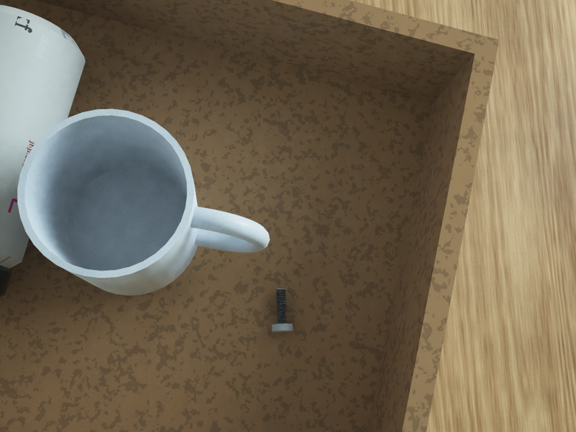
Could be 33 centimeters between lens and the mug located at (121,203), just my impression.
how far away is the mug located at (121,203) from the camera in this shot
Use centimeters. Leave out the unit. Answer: 39
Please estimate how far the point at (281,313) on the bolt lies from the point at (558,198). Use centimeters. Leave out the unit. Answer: 18
